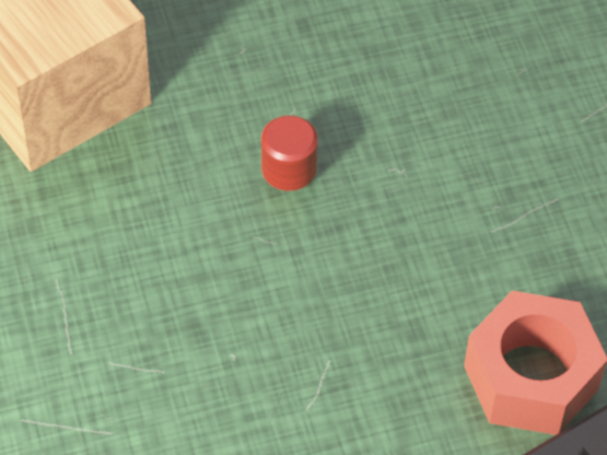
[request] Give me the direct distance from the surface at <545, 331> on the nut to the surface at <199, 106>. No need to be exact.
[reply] 0.15 m
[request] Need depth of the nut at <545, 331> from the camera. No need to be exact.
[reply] 0.68 m
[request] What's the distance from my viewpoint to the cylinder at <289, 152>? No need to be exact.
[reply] 0.7 m
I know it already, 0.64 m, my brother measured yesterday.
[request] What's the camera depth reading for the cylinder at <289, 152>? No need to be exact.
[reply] 0.64 m
